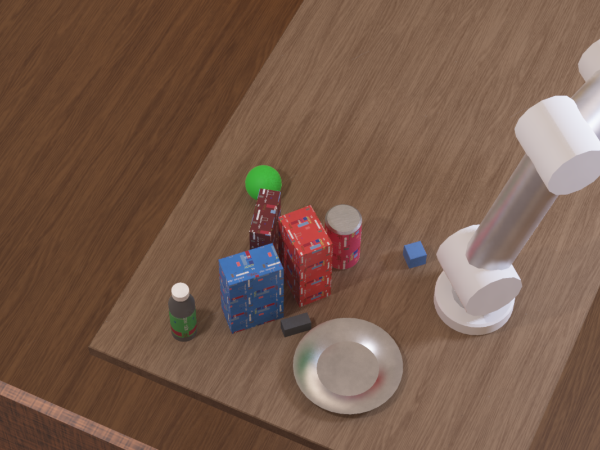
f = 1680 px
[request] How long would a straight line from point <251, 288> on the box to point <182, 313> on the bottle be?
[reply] 0.4 feet
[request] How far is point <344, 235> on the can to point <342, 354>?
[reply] 0.7 feet
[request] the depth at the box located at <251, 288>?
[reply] 9.5 feet
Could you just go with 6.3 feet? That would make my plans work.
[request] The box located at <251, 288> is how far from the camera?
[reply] 9.5 feet
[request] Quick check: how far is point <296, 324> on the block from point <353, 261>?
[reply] 0.6 feet
